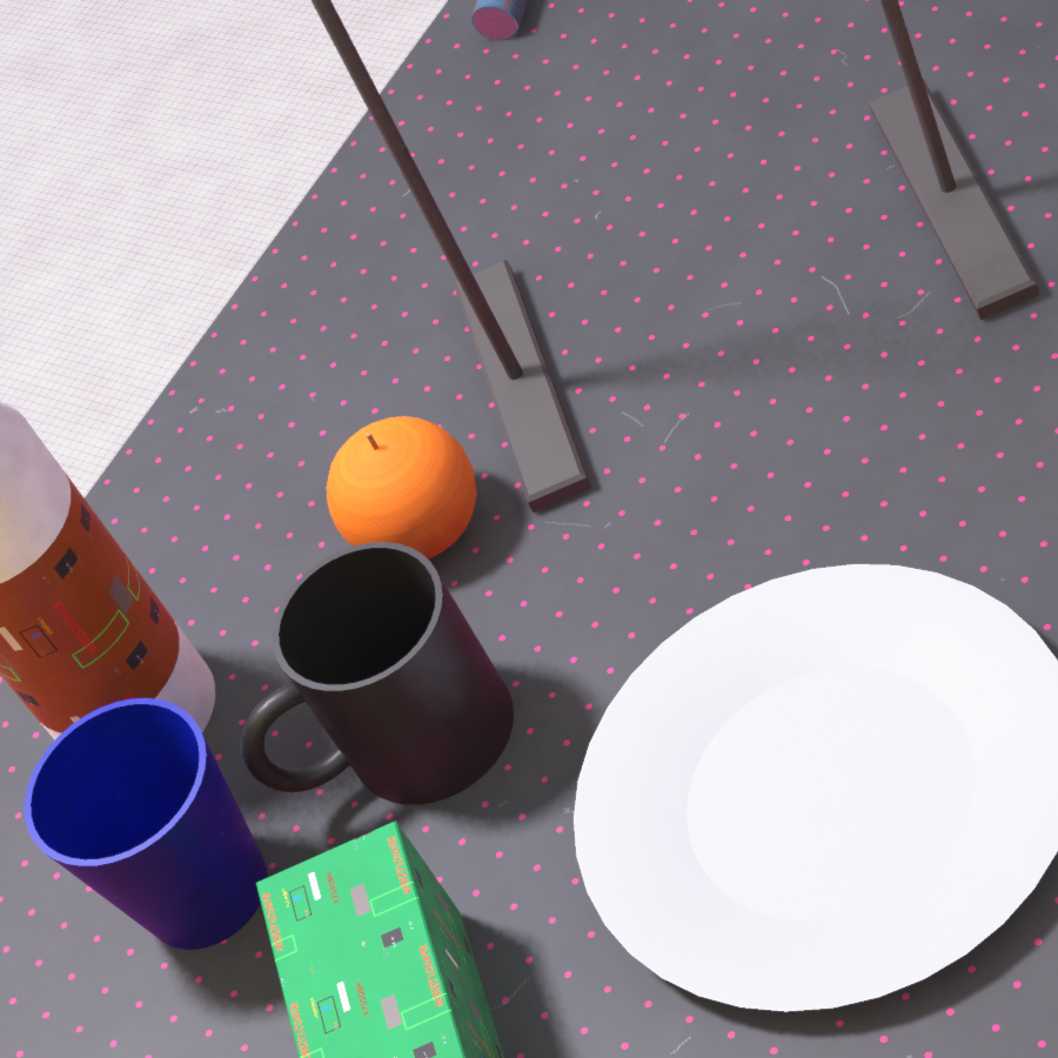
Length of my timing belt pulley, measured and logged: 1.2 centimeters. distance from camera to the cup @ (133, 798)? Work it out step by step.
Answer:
True size: about 11.3 cm
Endpoints: (82, 717), (198, 948)
Apparent size = sqrt((198 - 82)^2 + (948 - 717)^2) = 258 px
Focal length: about 2850 px
Distance from the camera = focal length * true size / apparent size = 2850 * 11.3 / 258 = 124.8 cm
